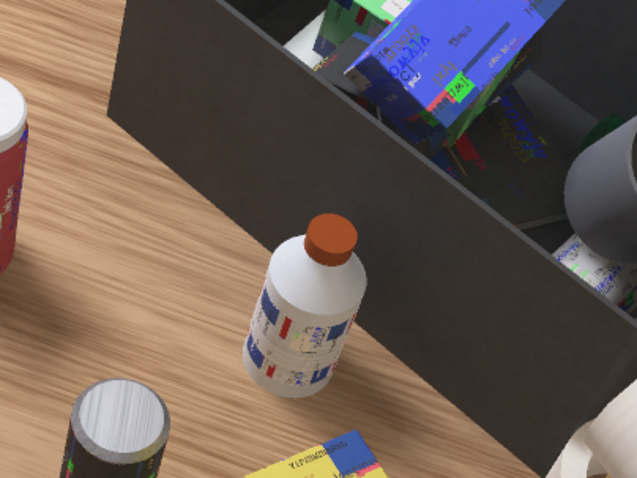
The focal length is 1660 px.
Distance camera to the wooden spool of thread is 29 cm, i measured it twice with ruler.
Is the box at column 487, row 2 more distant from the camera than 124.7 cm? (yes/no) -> no
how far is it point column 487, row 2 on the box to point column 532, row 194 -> 20.7 cm or so.
